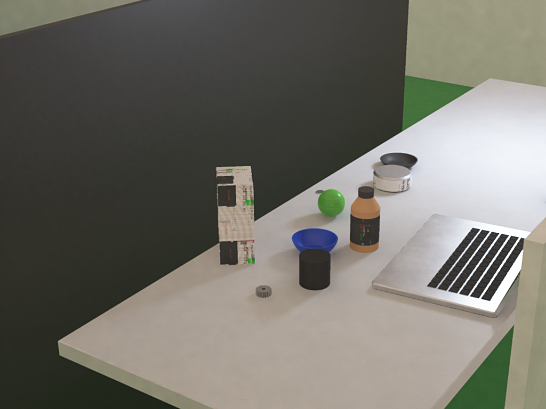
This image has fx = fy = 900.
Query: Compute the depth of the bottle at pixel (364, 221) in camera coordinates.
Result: about 1.7 m
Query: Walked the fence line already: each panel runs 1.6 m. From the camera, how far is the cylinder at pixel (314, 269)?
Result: about 1.6 m
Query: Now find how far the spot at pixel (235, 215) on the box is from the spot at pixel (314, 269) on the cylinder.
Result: about 0.2 m
